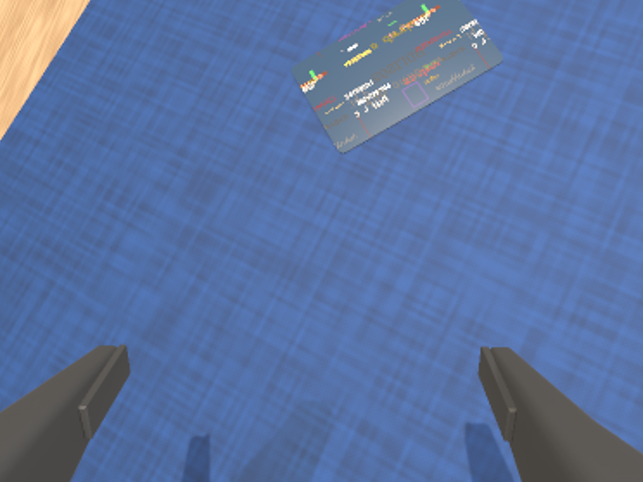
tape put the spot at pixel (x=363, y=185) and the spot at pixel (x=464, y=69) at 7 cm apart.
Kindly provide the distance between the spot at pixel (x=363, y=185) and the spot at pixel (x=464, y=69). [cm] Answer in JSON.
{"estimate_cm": 7}
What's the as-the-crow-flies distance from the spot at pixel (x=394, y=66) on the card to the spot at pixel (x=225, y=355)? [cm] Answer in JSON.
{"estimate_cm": 15.2}
